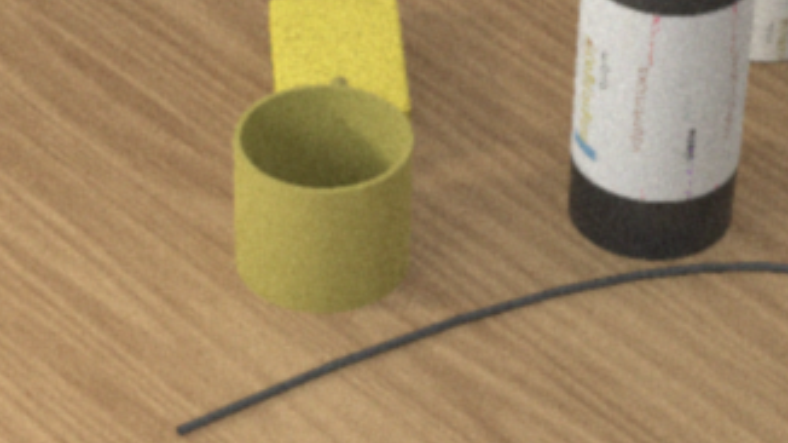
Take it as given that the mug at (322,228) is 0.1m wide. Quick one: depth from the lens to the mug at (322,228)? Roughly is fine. about 2m
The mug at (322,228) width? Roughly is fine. 0.1m
